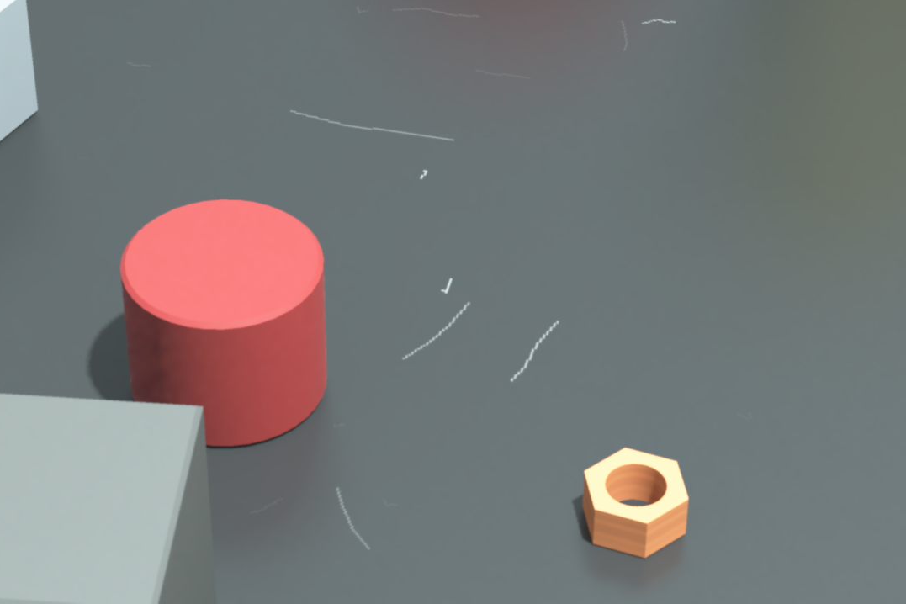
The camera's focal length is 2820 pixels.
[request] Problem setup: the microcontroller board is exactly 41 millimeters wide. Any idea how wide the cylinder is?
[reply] About 34 millimeters.
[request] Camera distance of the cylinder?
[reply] Maybe 478 millimeters.
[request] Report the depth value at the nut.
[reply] I'd say 485 millimeters.
